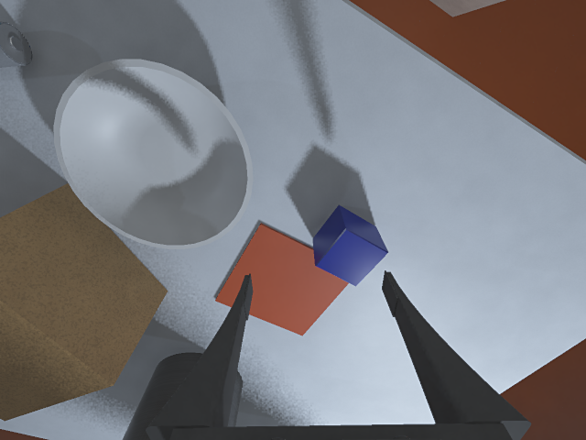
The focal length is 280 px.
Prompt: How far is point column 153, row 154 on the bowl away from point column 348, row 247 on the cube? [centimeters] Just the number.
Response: 13

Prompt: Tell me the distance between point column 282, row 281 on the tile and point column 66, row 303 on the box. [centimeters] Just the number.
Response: 13.3

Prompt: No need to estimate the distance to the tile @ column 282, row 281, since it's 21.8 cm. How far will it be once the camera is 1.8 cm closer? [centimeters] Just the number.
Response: 20

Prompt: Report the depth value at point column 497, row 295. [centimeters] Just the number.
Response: 22.5

